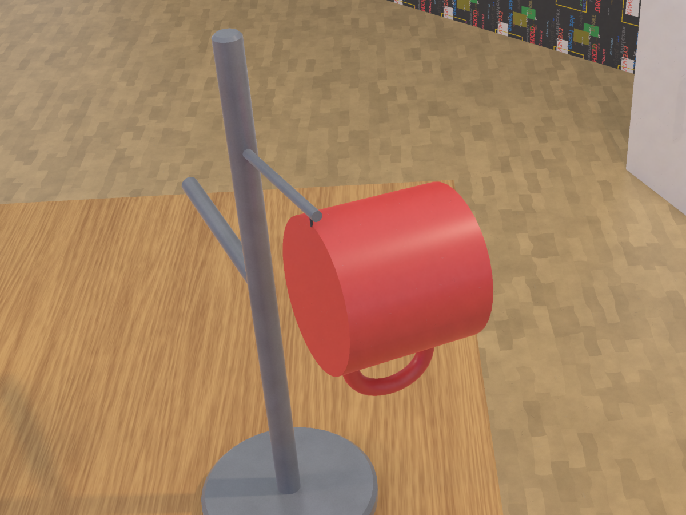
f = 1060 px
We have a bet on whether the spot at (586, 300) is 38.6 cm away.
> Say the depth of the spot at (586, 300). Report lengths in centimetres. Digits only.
214.9
